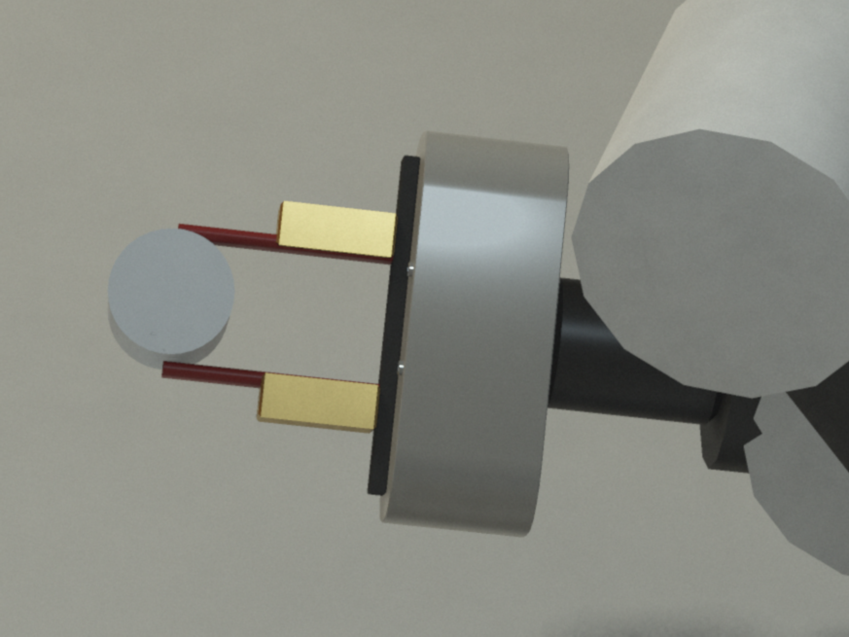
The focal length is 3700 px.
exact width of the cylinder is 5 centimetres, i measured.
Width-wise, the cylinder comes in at 5 centimetres.
